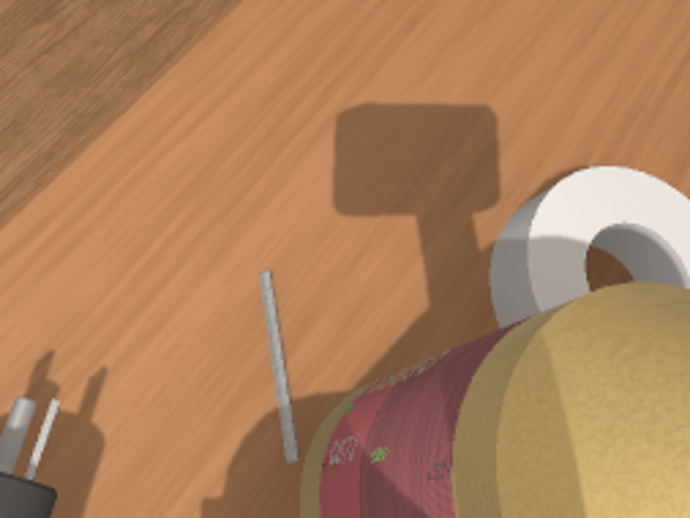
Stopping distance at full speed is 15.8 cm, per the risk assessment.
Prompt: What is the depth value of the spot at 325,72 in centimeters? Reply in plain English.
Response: The camera depth at the spot at 325,72 is 23.1 cm.

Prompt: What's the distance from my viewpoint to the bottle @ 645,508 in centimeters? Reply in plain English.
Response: The bottle @ 645,508 is at a depth of 10.1 cm.

